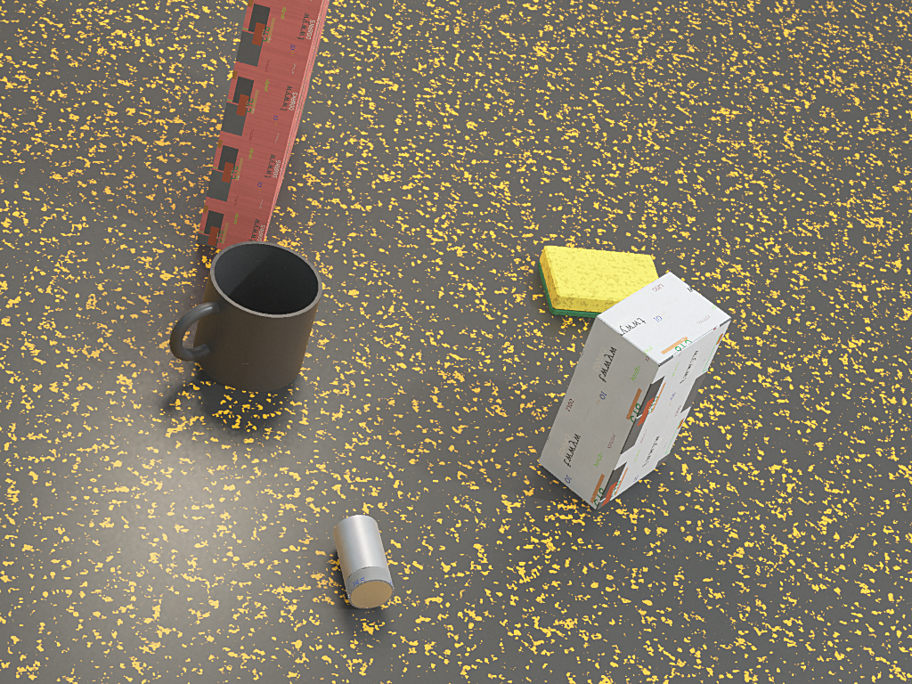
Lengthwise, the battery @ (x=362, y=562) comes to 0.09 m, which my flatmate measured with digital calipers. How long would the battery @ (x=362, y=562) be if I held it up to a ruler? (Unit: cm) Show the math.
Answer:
True size = 9.0 cm (given)
There's nothing to calculate: the length is 9.0 cm.
